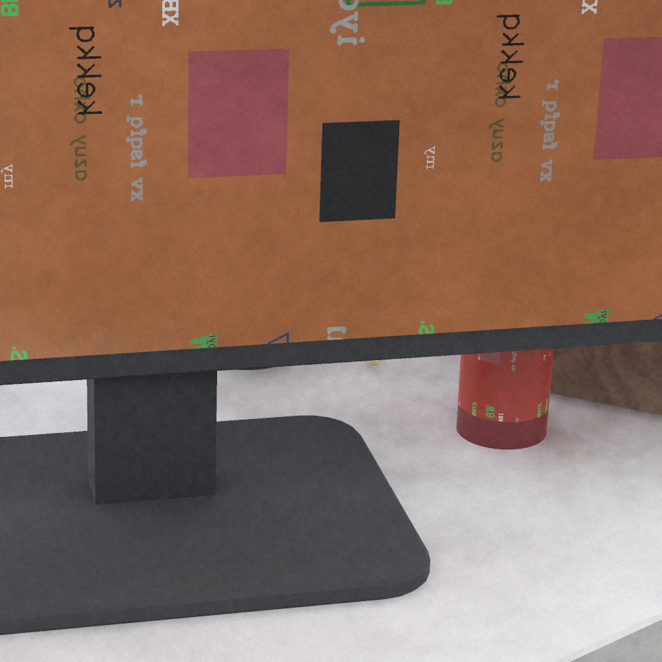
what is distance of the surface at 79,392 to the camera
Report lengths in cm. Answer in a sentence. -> It's roughly 108.5 cm from the lens.
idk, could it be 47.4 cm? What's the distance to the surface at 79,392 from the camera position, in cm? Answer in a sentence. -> That's 108.5 cm.
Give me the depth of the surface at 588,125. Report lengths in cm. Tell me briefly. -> Depth: 92.4 cm.
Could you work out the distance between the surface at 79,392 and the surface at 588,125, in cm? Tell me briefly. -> roughly 31.5 cm
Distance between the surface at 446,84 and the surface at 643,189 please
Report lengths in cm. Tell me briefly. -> Somewhere around 10.8 cm.
